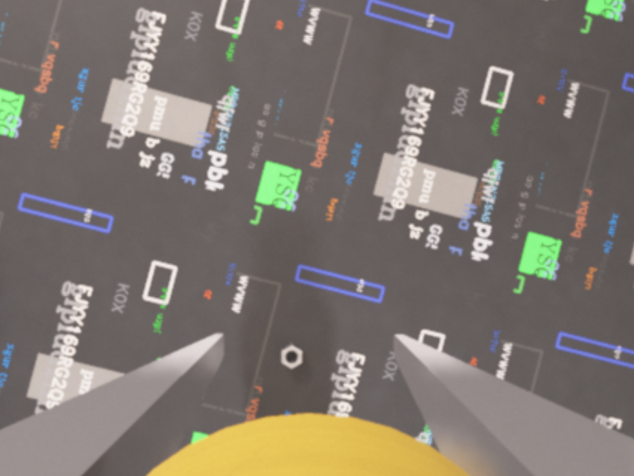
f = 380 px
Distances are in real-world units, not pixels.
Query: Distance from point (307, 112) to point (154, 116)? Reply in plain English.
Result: It comes to 10 centimetres.
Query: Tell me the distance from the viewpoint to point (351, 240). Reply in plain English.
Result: Somewhere near 25.5 centimetres.
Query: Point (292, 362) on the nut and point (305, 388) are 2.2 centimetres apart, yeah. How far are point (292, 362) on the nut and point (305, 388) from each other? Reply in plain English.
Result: I get 2.2 centimetres.
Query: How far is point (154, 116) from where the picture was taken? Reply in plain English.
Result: That's 24.6 centimetres.
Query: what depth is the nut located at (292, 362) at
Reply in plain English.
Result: That's 25.4 centimetres.
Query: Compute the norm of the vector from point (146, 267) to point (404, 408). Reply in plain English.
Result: I get 19.6 centimetres.
